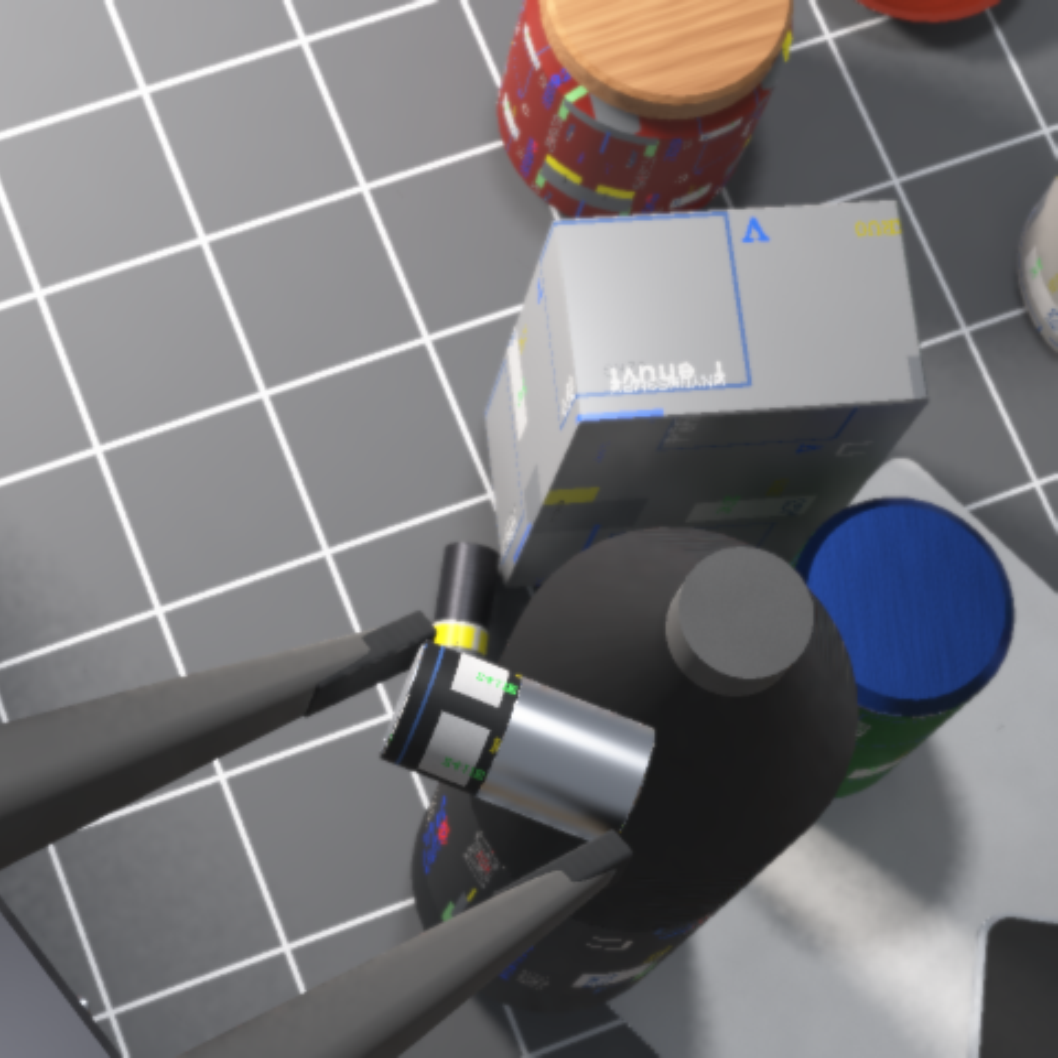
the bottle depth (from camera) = 0.685 m
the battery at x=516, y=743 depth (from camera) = 0.589 m
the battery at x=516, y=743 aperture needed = 0.026 m
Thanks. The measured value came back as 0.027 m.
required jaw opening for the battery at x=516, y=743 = 0.027 m
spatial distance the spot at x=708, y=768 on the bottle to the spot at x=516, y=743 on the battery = 0.115 m
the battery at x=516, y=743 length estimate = 0.054 m
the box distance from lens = 0.872 m
